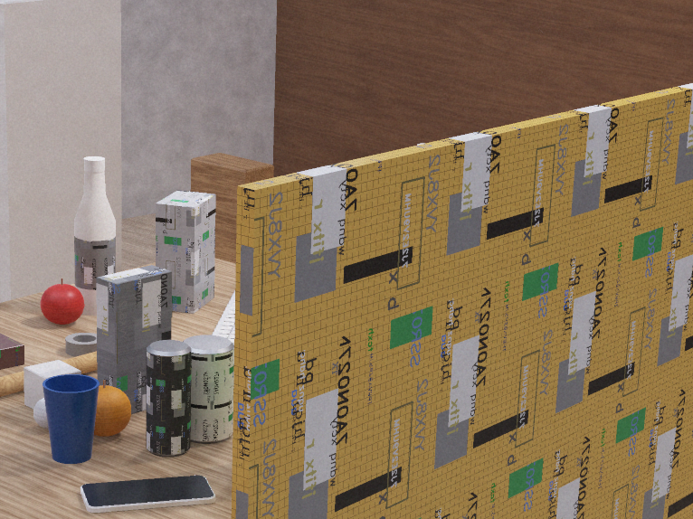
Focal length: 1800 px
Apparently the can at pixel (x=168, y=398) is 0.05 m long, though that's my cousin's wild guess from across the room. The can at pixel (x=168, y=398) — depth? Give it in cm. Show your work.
Actual size ≈ 14.1 cm
Opposite edges: (169, 340), (169, 457)
Size in pixels = 457 − 340 = 117 px
Distance = focal length × actual size ÷ size in pixels = 1800 × 14.1 ÷ 117 = 216.9 cm
